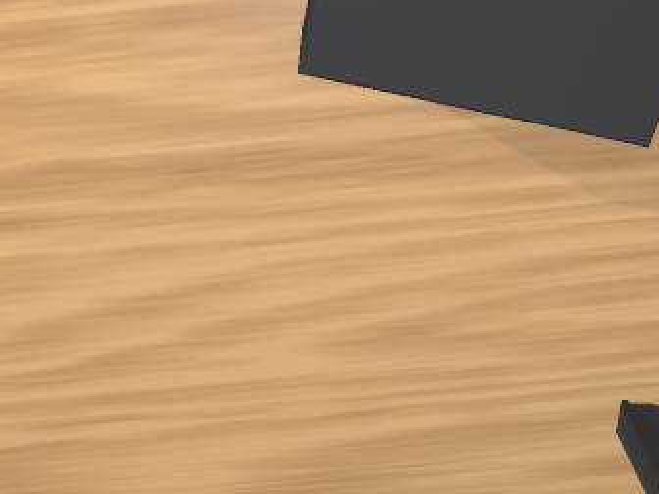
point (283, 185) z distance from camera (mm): 270
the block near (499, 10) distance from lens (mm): 183
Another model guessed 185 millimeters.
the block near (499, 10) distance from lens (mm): 183
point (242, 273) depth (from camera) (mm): 285
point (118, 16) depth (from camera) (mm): 245
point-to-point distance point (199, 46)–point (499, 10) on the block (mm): 105
